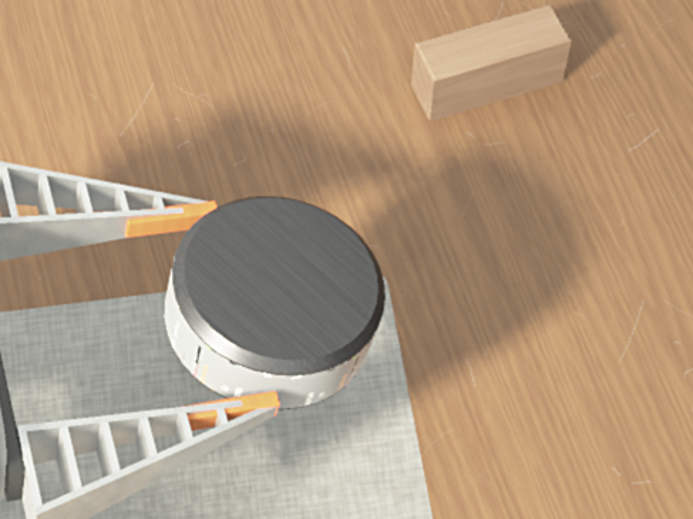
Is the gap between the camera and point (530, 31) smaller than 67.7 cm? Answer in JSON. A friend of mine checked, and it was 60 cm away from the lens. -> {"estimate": true}
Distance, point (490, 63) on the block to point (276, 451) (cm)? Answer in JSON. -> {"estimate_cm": 17.6}
